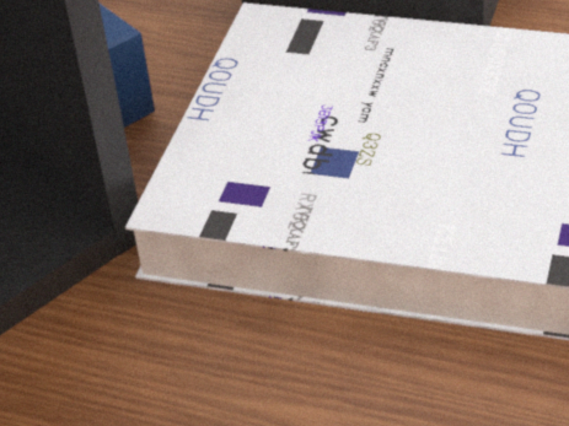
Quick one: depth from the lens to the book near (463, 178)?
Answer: 19.3 in.
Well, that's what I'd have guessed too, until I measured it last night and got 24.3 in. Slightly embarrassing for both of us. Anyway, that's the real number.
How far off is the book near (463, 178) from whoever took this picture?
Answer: 24.3 in.
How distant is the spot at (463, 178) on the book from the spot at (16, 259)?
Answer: 7.6 in.
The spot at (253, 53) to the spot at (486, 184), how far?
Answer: 5.7 in.
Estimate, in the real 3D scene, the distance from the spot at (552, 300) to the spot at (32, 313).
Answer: 8.6 in.
